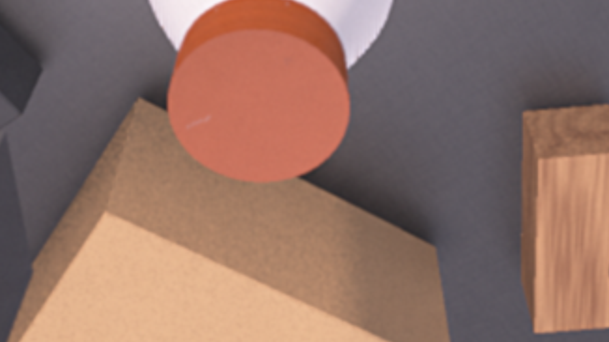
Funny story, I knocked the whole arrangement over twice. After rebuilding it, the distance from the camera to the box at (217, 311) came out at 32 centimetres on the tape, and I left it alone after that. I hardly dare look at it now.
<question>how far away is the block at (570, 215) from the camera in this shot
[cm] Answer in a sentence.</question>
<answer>It's 34.2 centimetres away.</answer>
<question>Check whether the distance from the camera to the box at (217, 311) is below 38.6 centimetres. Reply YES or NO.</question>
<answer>YES</answer>
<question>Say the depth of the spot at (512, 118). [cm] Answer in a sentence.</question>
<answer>It's 35.3 centimetres away.</answer>
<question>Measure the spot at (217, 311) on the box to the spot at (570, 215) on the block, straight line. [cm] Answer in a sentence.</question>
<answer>I get 12.6 centimetres.</answer>
